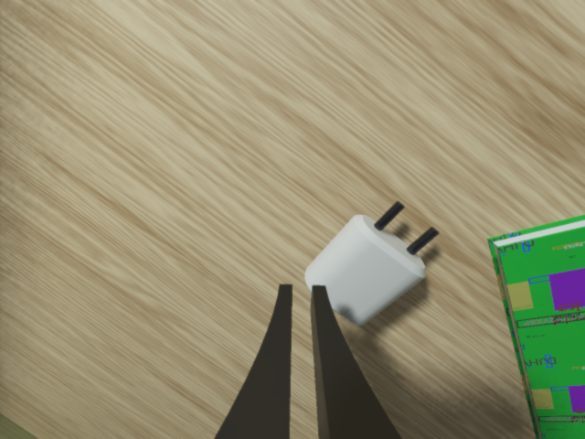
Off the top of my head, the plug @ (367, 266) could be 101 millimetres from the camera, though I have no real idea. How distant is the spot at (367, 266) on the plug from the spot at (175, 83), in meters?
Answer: 0.129 metres
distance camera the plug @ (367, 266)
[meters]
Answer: 0.1 metres
